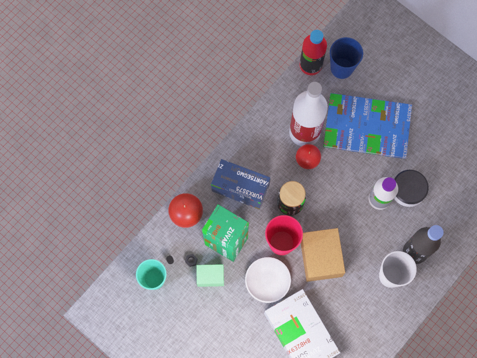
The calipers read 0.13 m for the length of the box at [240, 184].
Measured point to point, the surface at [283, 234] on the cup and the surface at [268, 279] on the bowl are 0.12 m apart.
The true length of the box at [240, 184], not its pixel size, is 0.13 m.
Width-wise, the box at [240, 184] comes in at 0.08 m.
